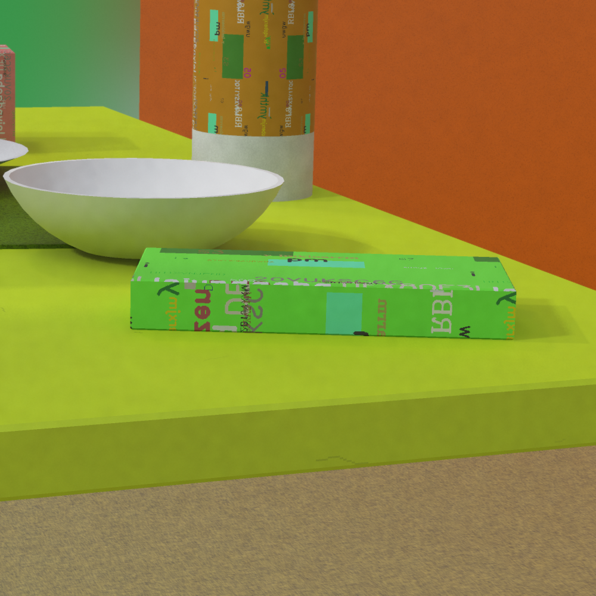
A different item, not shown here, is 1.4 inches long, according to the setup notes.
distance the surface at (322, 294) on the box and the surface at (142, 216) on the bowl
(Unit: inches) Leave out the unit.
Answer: 5.7
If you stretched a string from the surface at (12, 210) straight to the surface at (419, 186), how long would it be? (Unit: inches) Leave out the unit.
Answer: 163.9
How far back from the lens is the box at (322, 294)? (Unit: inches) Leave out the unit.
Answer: 32
